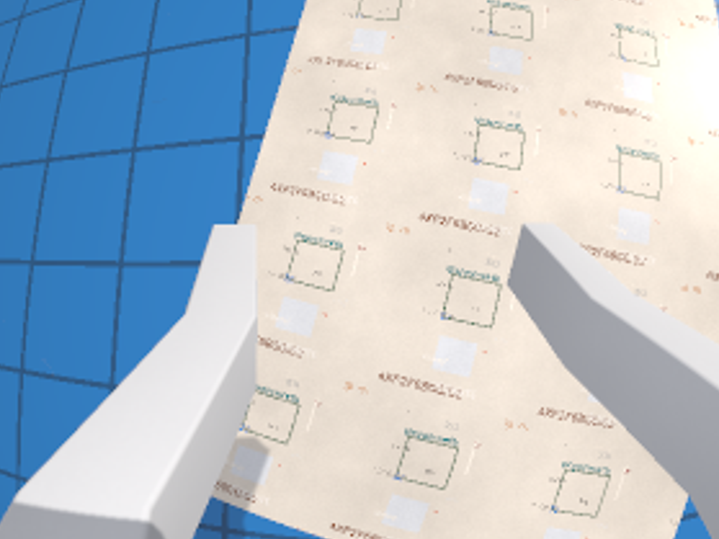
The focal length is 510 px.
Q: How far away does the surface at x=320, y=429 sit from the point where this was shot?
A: 189mm
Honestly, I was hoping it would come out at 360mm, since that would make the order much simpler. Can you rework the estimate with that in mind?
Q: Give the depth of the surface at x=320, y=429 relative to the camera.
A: 189mm
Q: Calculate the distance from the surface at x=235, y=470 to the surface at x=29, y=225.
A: 160mm
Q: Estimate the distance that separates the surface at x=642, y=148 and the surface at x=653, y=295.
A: 60mm
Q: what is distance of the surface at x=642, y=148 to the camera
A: 190mm
